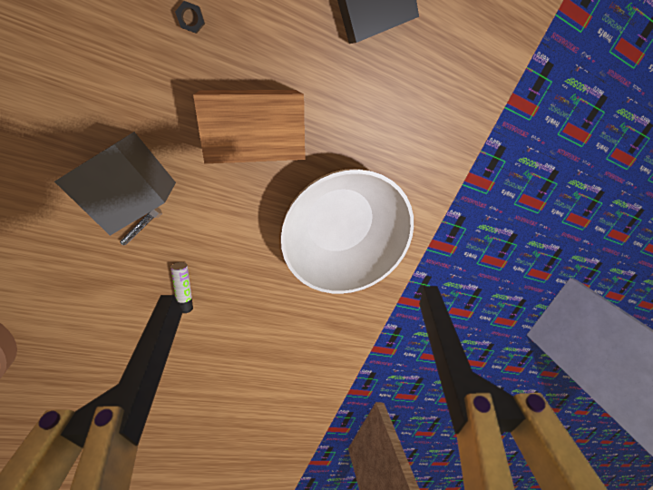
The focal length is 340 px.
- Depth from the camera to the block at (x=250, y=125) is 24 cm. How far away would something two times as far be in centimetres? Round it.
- That would be 48 cm.
